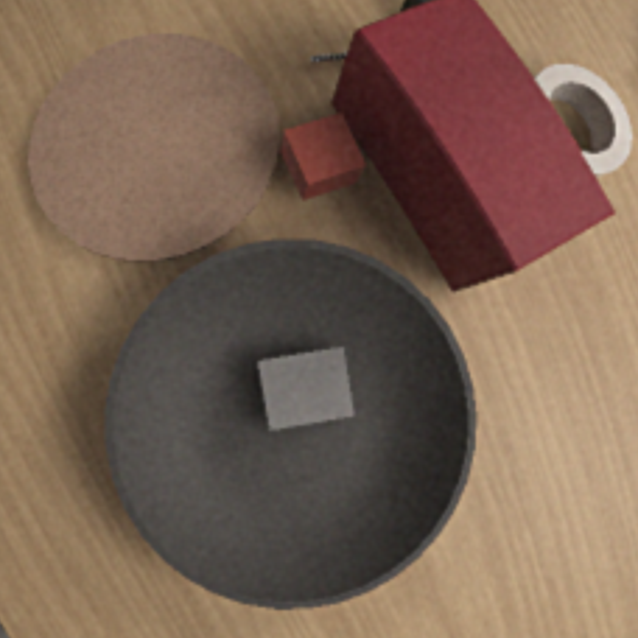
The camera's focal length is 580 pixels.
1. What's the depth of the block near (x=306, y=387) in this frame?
197 millimetres
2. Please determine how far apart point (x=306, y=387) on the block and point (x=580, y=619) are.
165 millimetres
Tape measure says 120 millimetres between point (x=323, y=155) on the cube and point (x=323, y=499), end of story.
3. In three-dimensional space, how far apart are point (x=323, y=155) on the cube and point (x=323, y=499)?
120 millimetres
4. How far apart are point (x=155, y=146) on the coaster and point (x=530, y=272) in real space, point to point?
148 millimetres
